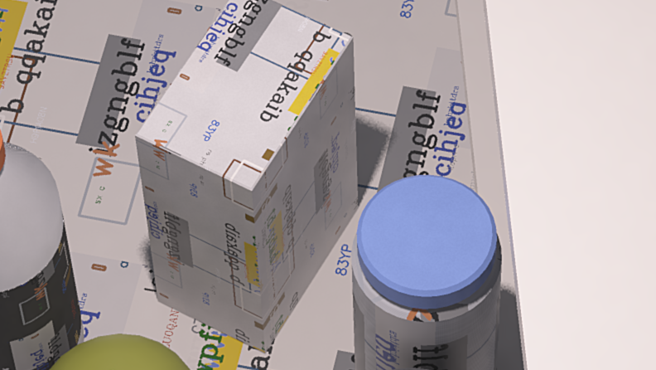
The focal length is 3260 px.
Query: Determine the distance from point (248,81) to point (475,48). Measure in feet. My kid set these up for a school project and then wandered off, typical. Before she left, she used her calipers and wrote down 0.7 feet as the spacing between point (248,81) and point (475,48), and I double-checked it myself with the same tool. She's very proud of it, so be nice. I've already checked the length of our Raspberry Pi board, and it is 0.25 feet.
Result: 0.7 feet
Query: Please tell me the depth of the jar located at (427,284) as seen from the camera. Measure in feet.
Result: 4.9 feet
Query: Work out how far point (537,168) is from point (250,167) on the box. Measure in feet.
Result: 0.5 feet
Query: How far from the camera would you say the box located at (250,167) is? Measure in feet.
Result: 5 feet
